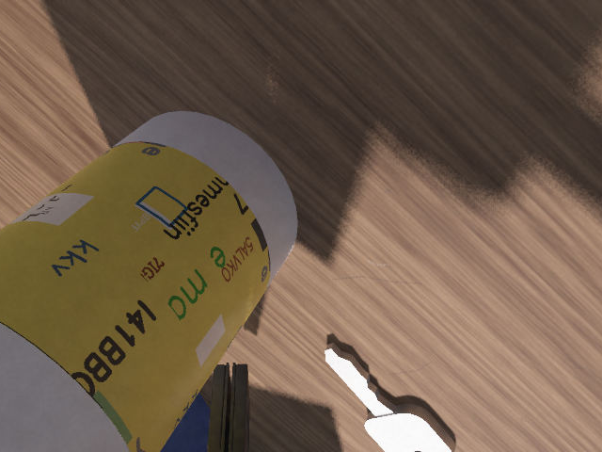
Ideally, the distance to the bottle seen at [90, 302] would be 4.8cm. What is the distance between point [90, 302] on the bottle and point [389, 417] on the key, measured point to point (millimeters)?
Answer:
97 mm
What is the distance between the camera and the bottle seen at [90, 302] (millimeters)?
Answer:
80 mm
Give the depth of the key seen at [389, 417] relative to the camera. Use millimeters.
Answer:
150 mm
